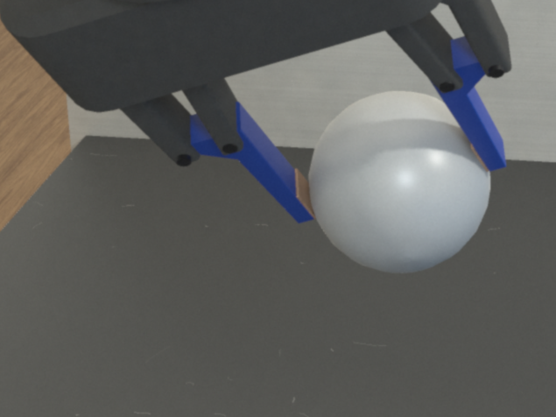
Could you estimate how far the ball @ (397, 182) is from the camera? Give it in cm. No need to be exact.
Around 64 centimeters.
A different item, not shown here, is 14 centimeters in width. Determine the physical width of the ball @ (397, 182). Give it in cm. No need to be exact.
Around 5 centimeters.
